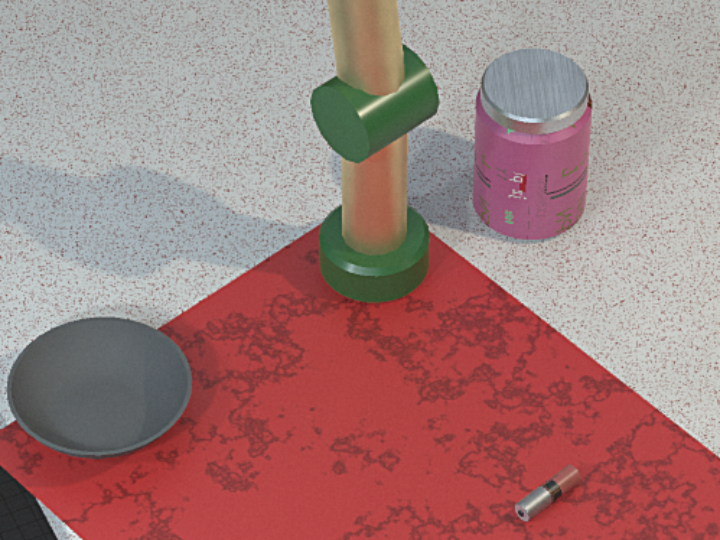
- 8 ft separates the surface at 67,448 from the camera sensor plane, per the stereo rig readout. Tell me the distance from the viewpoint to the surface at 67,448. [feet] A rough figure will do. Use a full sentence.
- The range from the camera to the surface at 67,448 is 8 ft.
